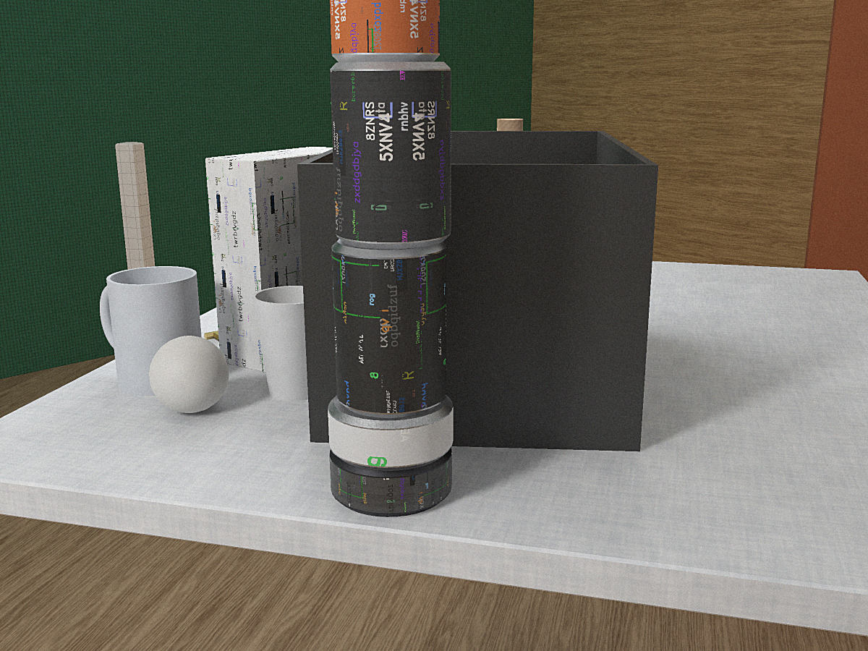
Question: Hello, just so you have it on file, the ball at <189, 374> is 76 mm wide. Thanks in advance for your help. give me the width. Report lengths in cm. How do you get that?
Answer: Real span ≈ 7.6 cm (from the question)
There's nothing to calculate: the width is 7.6 cm.
